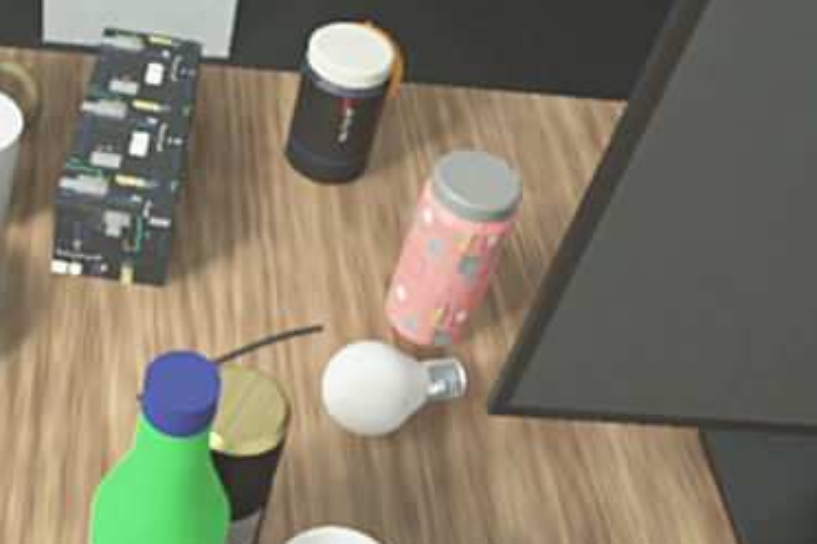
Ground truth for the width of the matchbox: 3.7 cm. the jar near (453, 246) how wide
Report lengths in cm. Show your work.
Depth ≈ 72.5 cm
Opposite edges: (411, 230), (494, 265)
Size in pixels = sqrt((494 - 411)^2 + (265 - 230)^2) = 90 px
Focal length ≈ 1130 px
Physical size = depth * size in pixels / focal length = 72.5 * 90 / 1130 = 5.8 cm
